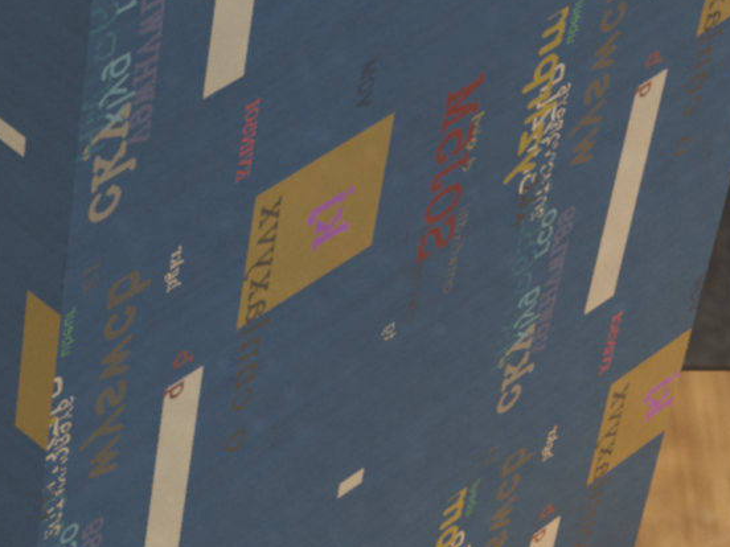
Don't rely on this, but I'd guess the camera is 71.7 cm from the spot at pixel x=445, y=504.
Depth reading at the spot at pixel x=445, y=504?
approx. 76.2 cm
